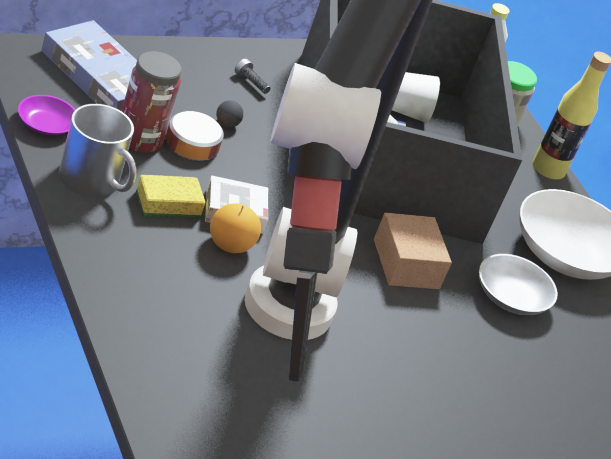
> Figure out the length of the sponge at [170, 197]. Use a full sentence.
The longest visible dimension of the sponge at [170, 197] is 0.3 feet.
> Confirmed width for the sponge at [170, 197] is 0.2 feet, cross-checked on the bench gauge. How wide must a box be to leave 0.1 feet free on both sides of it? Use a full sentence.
Going by the figure you gave, it's 0.4 feet.
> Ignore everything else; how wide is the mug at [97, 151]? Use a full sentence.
The true width of the mug at [97, 151] is 0.3 feet.
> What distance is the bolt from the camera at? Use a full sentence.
The camera sees the bolt at a depth of 8.6 feet.
